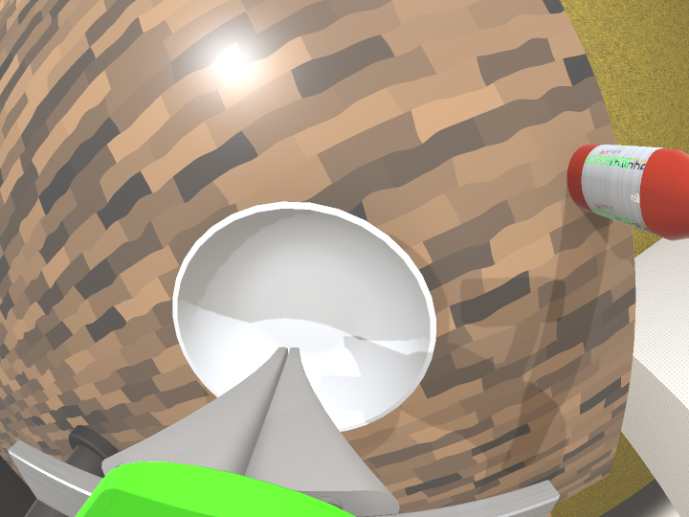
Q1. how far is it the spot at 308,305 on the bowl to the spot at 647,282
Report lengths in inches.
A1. 58.2 in

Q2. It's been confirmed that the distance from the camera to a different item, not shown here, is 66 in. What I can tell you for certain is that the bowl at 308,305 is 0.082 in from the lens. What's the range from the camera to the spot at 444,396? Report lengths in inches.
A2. 8.2 in

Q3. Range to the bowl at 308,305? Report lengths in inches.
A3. I think there's been a mix-up: it looks like 7.2 in, not 0.082 in.

